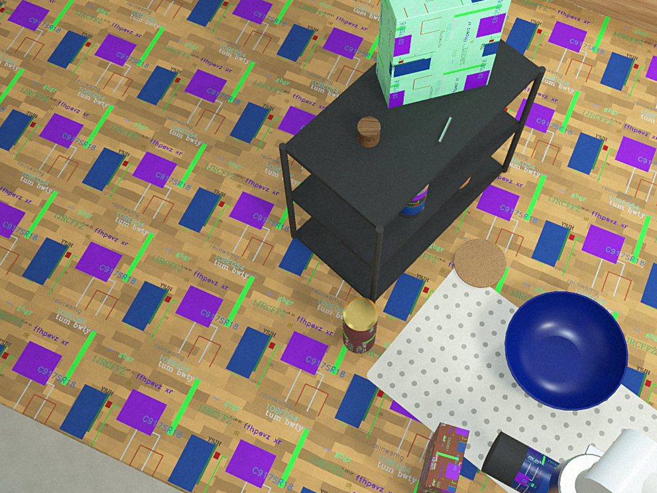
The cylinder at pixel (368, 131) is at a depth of 1153 mm.
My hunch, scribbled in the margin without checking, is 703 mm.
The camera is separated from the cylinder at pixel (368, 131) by 1153 mm.
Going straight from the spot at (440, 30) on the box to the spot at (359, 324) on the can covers 447 mm.
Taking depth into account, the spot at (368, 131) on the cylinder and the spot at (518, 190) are 447 mm apart.
